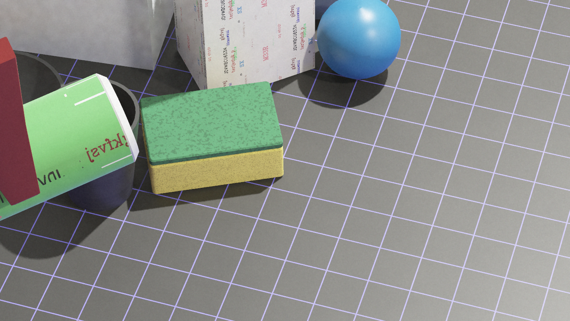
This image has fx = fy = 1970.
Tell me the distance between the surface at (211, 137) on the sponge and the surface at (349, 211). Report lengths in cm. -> 12 cm
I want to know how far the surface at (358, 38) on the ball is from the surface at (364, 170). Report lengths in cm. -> 10 cm
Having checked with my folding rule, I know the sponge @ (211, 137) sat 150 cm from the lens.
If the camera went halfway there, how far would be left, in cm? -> 75 cm
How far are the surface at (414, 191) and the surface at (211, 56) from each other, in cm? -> 19 cm
